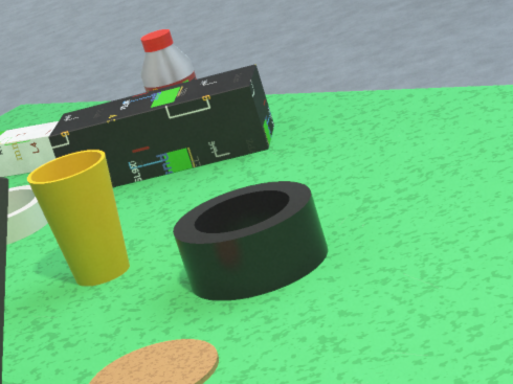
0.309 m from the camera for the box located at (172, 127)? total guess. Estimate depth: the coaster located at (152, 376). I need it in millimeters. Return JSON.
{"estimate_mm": 1105}
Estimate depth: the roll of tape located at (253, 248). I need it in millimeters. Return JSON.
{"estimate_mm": 1181}
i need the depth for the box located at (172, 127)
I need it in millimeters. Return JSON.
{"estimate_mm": 1516}
